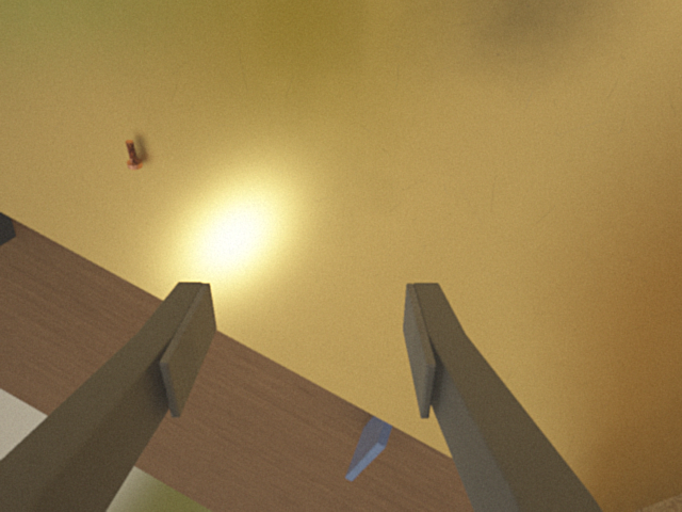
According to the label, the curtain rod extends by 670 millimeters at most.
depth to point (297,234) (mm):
340
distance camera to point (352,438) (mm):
2338
